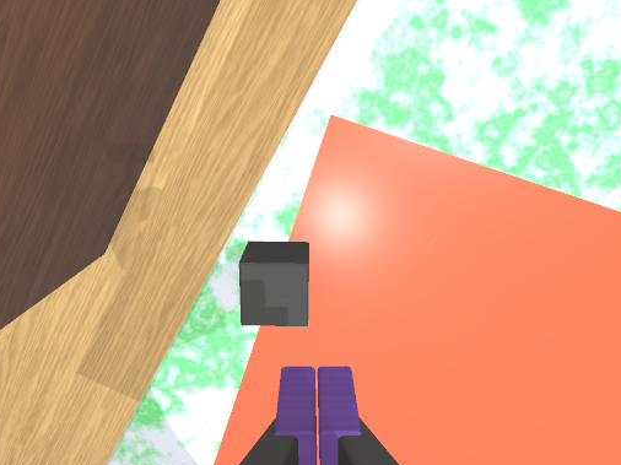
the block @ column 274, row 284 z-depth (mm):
205
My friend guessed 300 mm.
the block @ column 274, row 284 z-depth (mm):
205
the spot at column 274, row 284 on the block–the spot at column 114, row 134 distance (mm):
620
